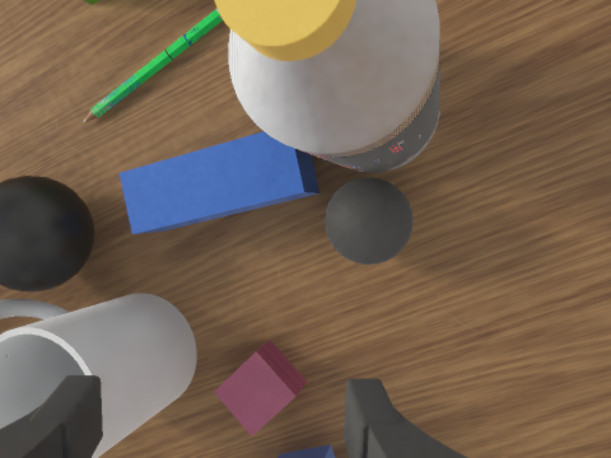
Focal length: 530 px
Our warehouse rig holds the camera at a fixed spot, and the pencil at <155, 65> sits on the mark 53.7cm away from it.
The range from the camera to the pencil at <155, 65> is 53.7cm.
